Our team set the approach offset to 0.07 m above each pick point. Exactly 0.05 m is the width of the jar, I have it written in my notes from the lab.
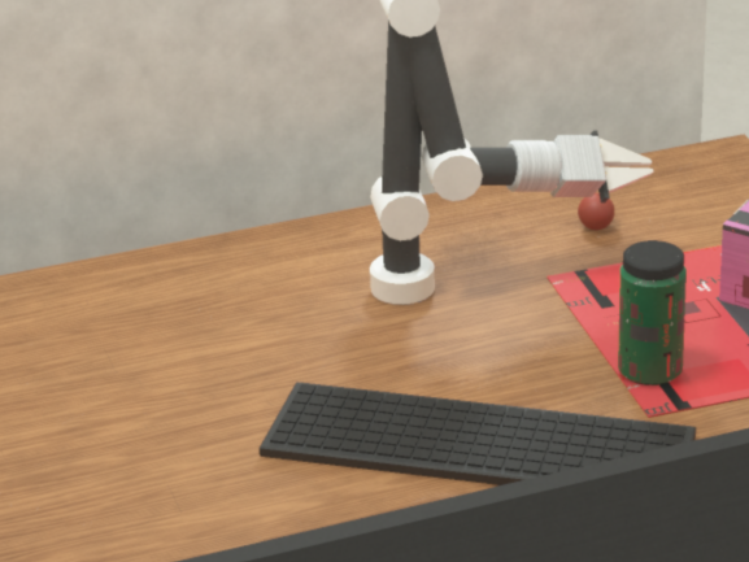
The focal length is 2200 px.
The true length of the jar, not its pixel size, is 0.11 m.
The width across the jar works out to 0.05 m.
